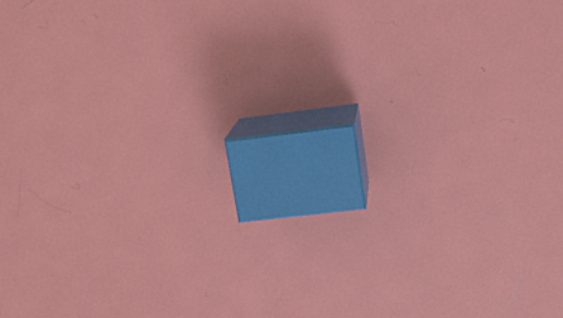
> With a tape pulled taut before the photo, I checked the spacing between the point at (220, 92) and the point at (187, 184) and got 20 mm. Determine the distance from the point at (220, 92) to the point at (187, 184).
20 mm
